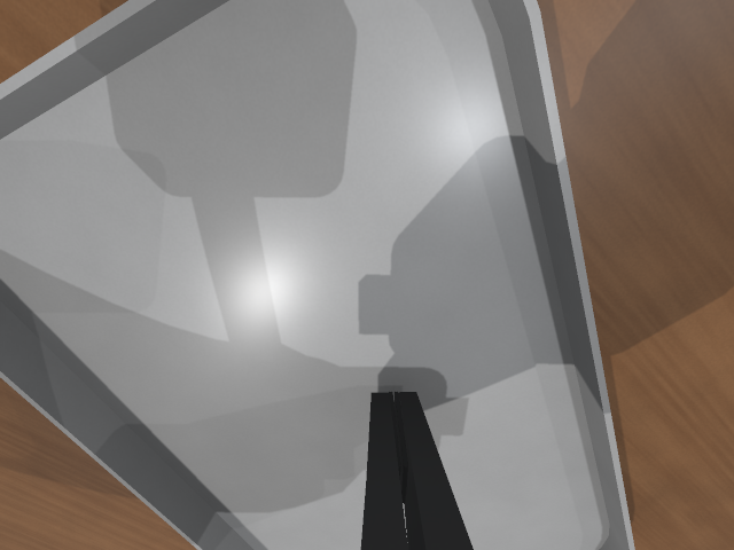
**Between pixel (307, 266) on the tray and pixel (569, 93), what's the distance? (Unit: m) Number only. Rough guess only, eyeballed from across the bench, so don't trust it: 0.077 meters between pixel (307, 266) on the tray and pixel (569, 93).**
0.082

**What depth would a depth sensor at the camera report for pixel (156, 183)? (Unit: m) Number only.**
0.089

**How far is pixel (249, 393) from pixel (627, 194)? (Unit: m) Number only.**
0.136

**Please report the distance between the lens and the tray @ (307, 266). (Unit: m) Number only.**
0.099

